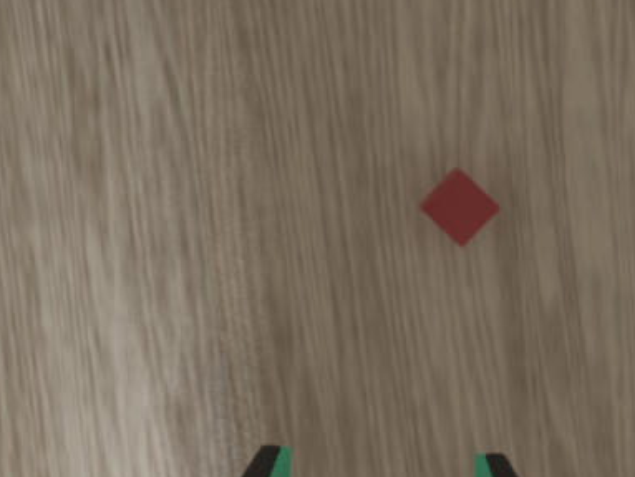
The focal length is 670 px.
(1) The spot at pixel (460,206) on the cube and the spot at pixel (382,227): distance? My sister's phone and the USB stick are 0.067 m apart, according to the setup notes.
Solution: Roughly 0.059 m in a straight line.
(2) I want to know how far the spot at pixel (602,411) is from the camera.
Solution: The depth is 0.436 m.
